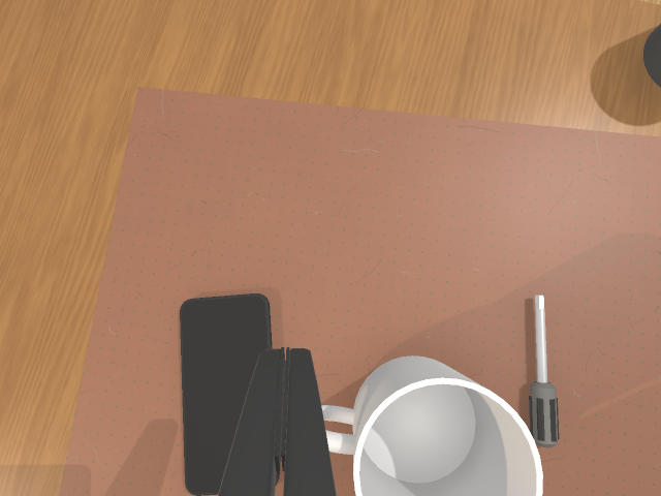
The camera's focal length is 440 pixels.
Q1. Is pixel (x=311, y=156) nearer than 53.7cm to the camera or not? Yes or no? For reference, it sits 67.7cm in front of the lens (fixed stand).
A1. No

